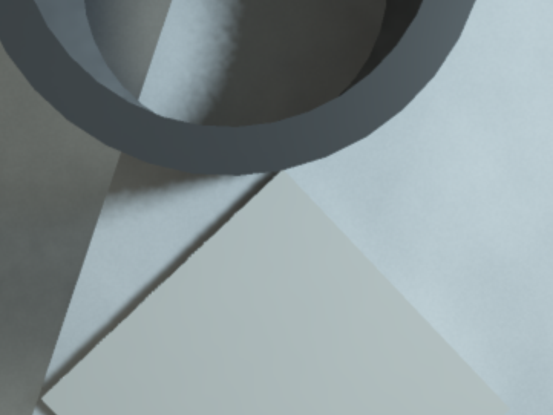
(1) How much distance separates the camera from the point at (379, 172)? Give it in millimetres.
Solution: 169
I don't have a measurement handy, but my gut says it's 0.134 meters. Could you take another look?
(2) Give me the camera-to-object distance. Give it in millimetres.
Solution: 169
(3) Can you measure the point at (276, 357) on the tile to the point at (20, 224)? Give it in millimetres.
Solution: 72
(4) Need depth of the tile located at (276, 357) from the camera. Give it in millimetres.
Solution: 165
